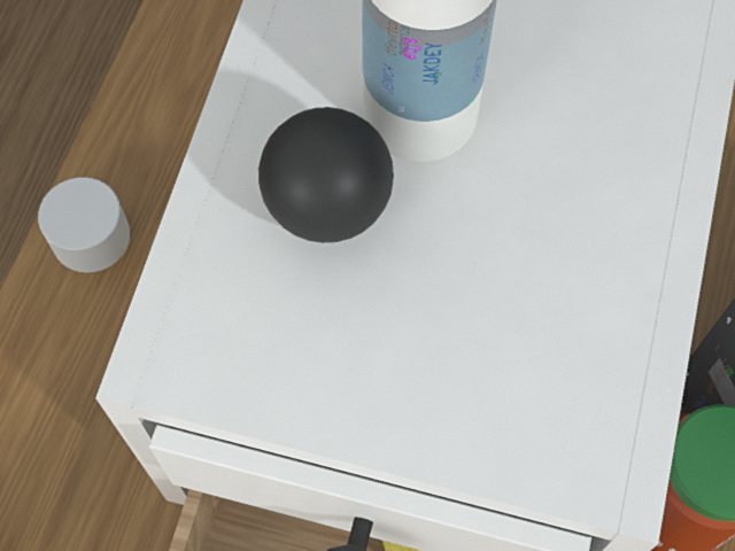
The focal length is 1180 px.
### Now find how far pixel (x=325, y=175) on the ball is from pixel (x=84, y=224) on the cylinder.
0.305 m

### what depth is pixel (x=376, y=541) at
0.722 m

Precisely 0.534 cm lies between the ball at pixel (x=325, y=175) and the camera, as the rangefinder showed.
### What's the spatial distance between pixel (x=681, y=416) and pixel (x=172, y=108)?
0.42 m

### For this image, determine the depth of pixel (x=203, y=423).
0.552 m

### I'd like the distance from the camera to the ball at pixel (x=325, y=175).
About 0.534 m, going by the photo. Is 0.534 cm a typo?

